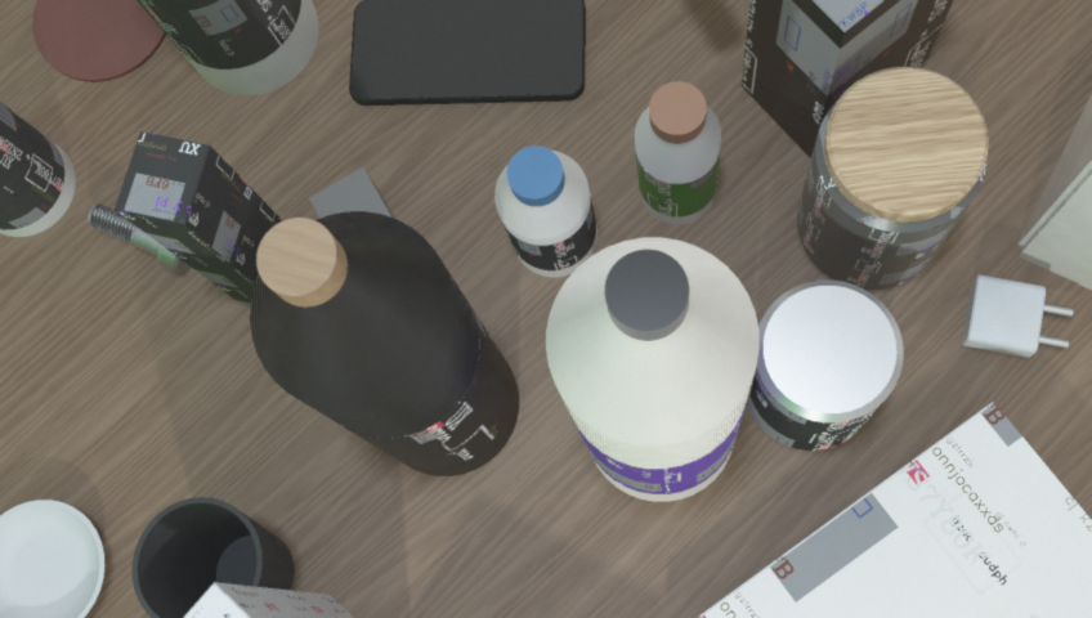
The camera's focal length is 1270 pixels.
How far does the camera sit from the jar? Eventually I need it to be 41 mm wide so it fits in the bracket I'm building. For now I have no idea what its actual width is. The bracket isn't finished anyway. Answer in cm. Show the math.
True size ≈ 8.2 cm
Edges: (819, 131), (955, 222)
Size in pixels = √((955 - 819)² + (222 - 131)²) = 164 px
Depth = focal length · true size / size in pixels = 1270 · 8.2 / 164 = 63.5 cm
